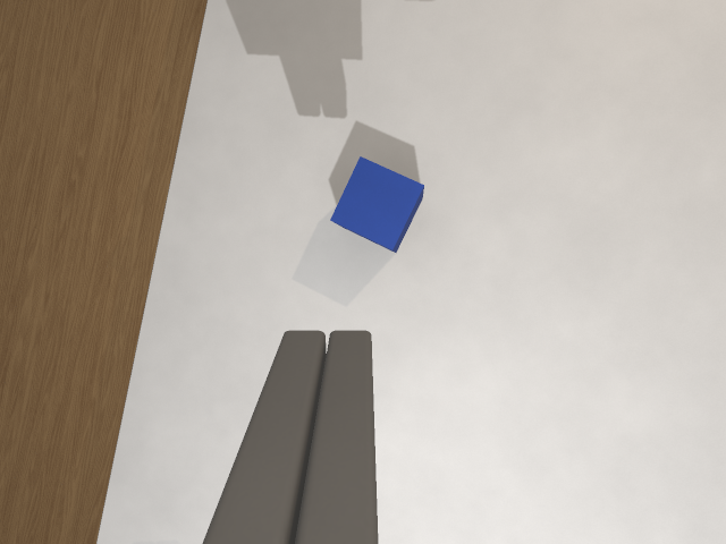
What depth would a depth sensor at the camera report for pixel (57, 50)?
That's 1115 millimeters.
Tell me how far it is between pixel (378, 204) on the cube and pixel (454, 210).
roughly 61 millimeters
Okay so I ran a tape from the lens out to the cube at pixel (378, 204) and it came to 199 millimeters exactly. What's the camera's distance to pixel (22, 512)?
1158 millimeters from the camera.
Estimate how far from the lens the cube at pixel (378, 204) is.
The depth is 199 millimeters.
